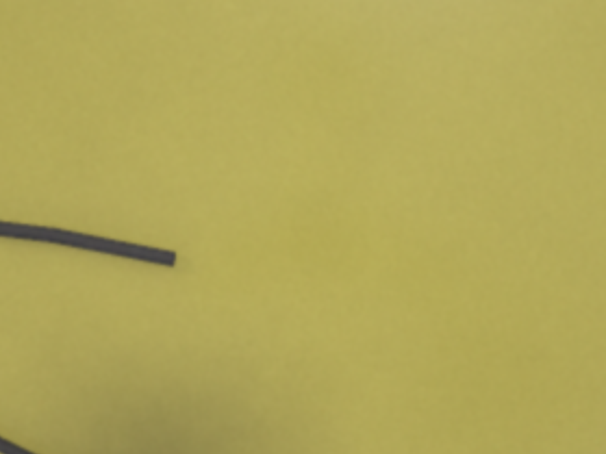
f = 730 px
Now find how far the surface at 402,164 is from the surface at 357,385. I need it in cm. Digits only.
8.1

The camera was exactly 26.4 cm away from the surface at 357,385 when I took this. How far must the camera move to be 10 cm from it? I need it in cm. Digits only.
16.4

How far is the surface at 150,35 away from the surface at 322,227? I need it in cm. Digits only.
8.2

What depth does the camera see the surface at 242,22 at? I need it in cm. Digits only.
24.1

